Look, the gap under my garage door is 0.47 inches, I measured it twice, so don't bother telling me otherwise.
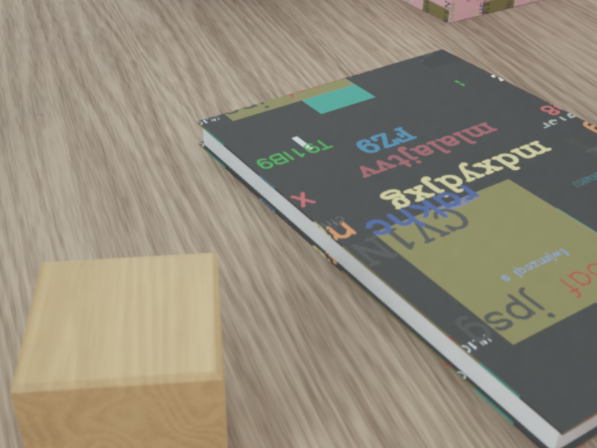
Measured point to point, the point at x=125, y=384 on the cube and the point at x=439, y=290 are 4.4 inches apart.
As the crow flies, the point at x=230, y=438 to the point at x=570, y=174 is 6.4 inches.
